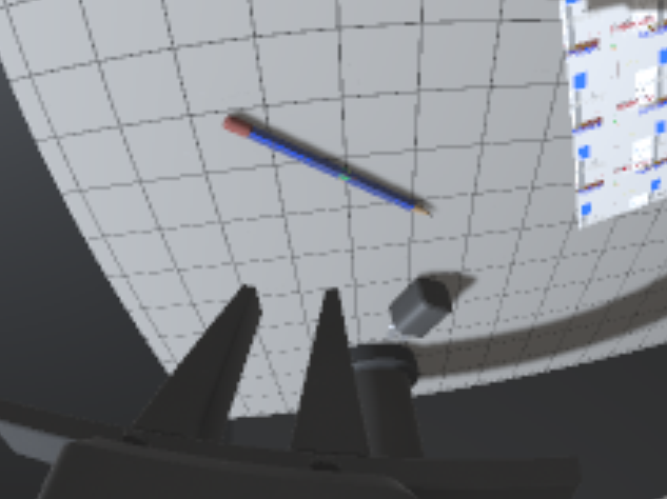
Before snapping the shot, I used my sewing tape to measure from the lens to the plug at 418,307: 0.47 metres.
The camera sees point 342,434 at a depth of 0.112 metres.
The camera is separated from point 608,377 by 0.898 metres.
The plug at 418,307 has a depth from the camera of 0.47 metres.
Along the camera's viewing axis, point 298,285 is 0.483 metres out.
